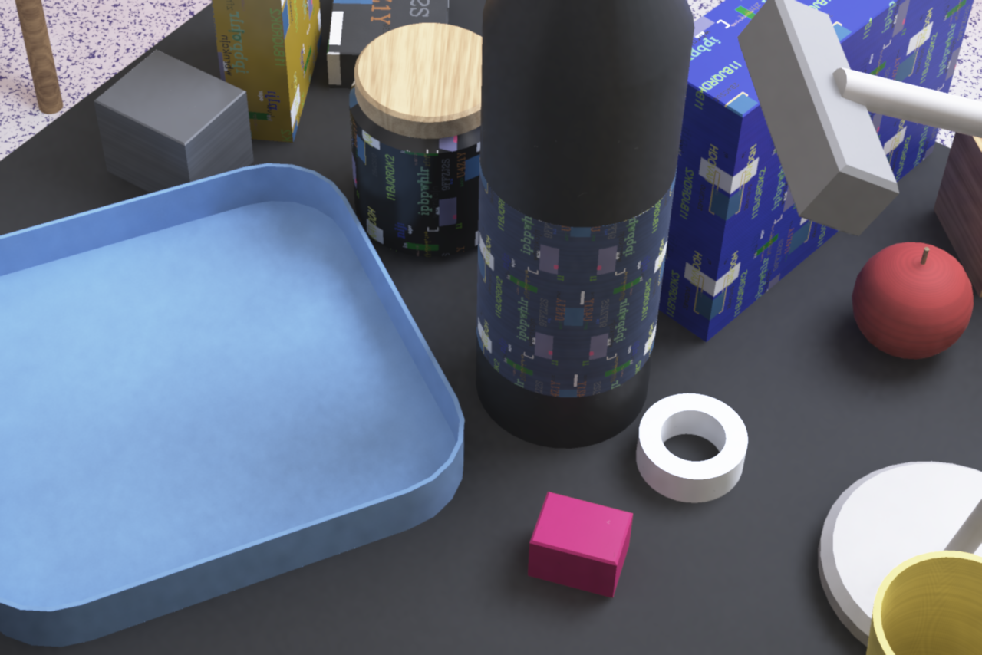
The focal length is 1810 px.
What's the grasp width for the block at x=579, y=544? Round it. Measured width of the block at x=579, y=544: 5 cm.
5 cm
